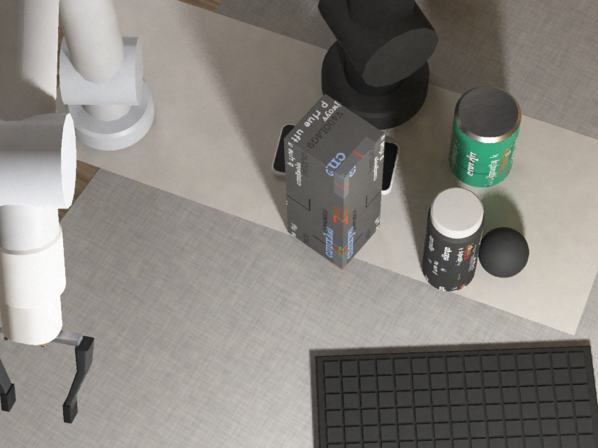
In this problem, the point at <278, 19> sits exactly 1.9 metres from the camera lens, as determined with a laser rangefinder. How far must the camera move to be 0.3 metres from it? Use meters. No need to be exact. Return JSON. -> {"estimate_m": 1.6}
